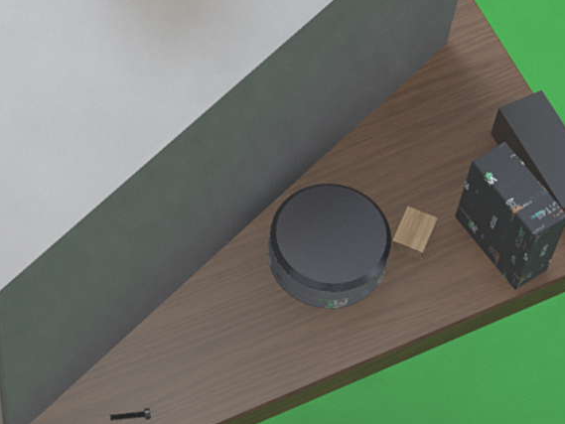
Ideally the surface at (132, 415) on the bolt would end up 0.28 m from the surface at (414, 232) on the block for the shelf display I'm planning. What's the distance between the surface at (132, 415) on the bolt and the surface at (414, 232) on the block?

Around 0.24 m.

